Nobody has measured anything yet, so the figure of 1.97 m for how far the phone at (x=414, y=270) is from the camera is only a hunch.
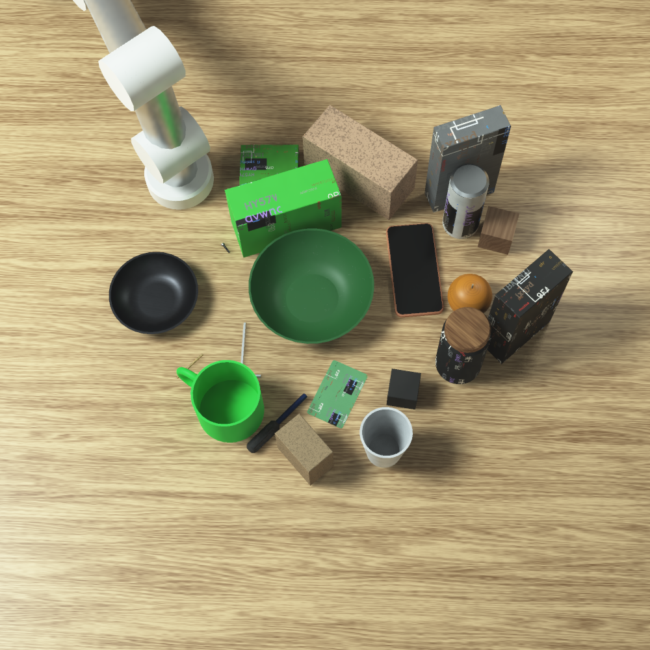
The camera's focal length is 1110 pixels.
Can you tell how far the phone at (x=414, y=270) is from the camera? around 1.6 m
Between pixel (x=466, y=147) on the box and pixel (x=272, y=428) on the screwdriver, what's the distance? around 0.46 m
